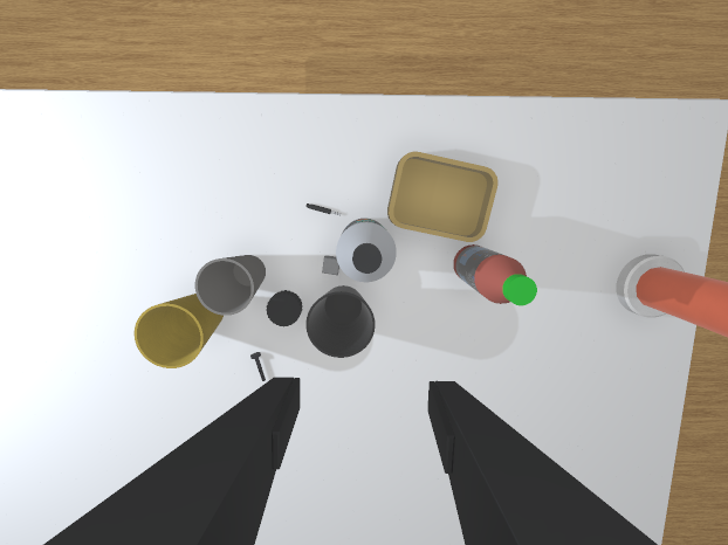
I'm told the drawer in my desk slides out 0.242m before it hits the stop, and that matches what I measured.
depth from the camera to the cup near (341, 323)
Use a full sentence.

The cup near (341, 323) is at a depth of 0.566m.

